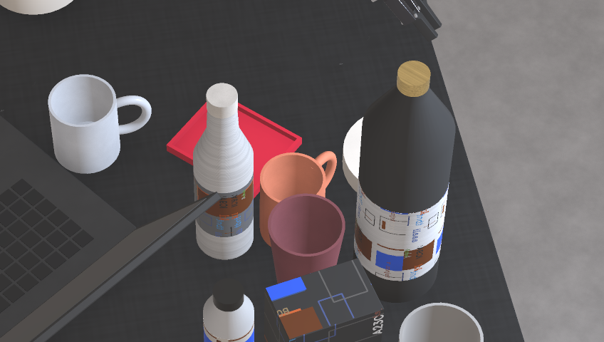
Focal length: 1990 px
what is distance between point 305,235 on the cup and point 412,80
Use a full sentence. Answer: In the real scene, point 305,235 on the cup and point 412,80 are separated by 0.28 m, point to point.
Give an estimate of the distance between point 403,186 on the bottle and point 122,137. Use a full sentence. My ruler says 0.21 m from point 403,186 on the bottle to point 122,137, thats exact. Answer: The 3D distance between point 403,186 on the bottle and point 122,137 comes to 0.21 m.
